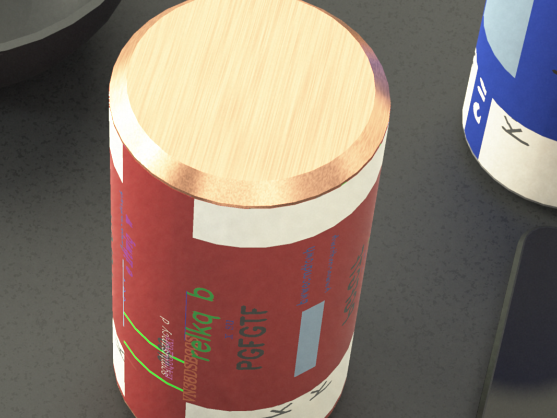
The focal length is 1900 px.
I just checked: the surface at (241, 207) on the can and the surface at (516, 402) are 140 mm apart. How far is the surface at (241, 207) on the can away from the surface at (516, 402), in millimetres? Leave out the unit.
140
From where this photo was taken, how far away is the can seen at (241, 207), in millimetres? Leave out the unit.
434
